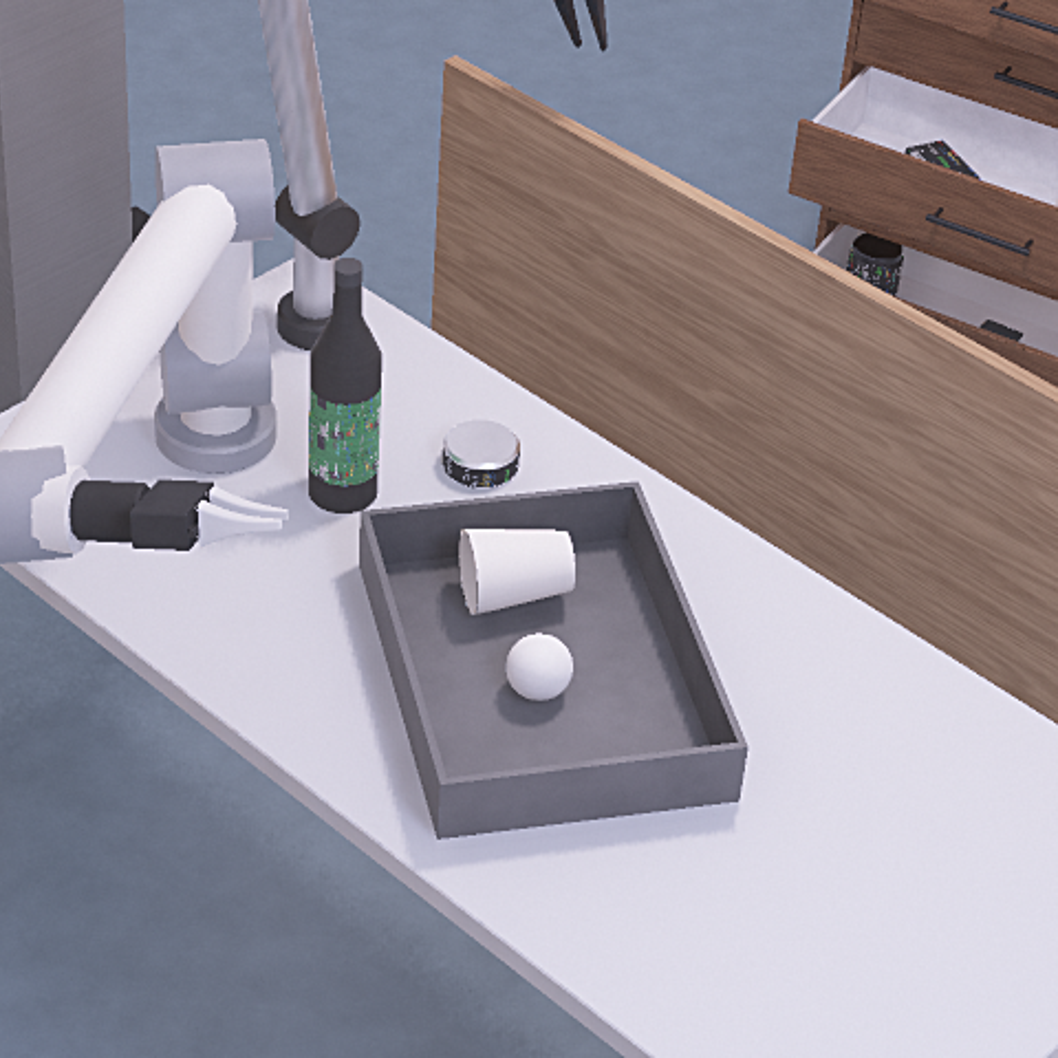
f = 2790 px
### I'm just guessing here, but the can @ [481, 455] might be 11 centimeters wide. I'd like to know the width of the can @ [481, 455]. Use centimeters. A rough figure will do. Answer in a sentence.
It's about 8 centimeters across.

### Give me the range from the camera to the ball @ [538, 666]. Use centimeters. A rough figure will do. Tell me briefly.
Maybe 276 centimeters.

